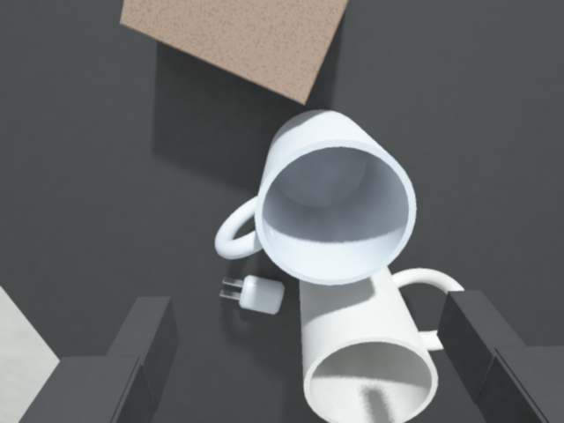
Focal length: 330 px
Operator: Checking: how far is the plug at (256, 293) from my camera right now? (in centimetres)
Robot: 25.9 cm
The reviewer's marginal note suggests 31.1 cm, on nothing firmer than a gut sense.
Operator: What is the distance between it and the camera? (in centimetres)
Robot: 25.9 cm
